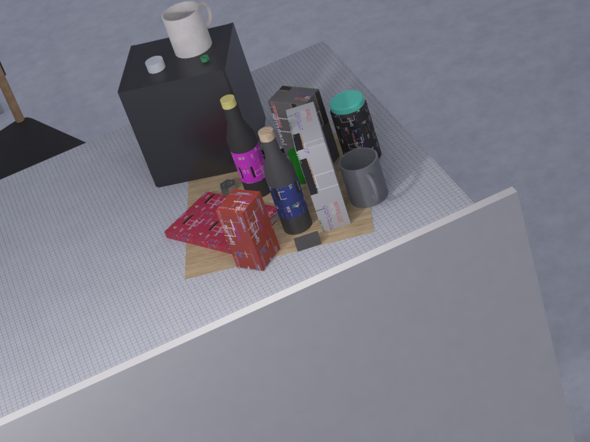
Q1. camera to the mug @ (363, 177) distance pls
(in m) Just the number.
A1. 2.81

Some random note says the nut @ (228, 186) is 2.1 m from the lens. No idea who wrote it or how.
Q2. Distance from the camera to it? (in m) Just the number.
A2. 3.05

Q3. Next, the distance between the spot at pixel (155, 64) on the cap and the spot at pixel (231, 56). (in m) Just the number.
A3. 0.16

